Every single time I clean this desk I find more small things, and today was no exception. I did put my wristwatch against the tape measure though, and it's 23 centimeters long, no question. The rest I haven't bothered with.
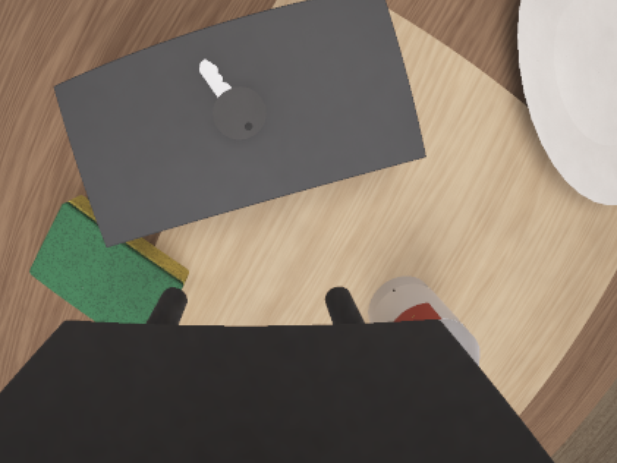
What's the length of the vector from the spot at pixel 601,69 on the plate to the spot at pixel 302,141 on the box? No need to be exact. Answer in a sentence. As the crow flies, the spot at pixel 601,69 on the plate to the spot at pixel 302,141 on the box is 27 centimeters.
